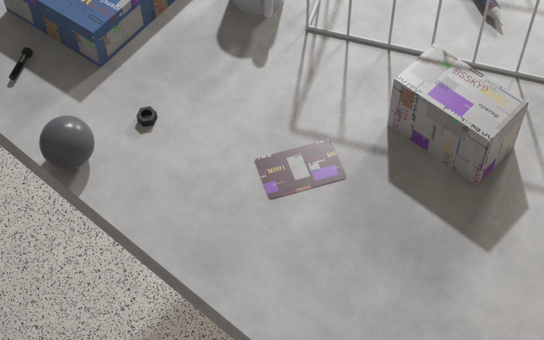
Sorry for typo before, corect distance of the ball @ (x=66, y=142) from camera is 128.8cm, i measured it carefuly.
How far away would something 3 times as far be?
386.4cm.
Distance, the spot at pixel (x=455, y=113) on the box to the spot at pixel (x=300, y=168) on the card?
Around 22.9cm.
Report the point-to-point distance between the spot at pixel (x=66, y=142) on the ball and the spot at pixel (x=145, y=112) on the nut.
Around 14.7cm.
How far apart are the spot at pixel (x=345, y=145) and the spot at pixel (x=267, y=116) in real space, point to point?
Around 12.4cm.
